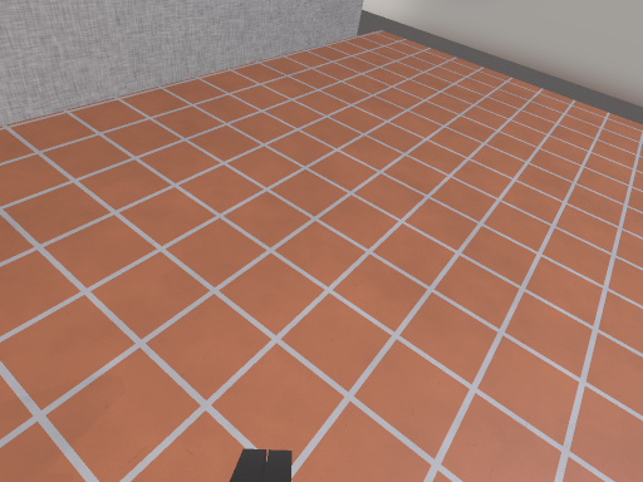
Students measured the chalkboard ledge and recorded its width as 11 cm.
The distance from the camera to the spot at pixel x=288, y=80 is 56.7 cm.
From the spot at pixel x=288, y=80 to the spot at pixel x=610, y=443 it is 52.7 cm.
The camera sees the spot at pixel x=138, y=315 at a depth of 25.2 cm.
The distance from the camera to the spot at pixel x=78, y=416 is 20.3 cm.
